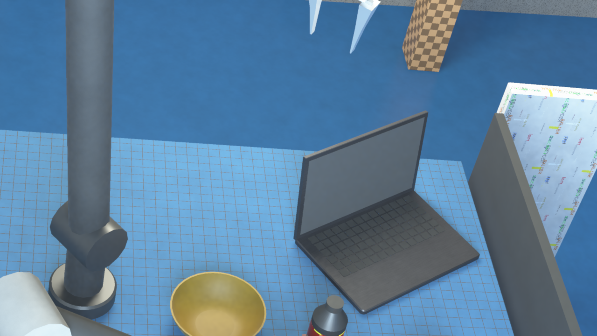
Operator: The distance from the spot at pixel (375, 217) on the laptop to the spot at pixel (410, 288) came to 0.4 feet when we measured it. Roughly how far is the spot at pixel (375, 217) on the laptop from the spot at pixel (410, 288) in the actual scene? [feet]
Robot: Using the given value, 0.4 feet.
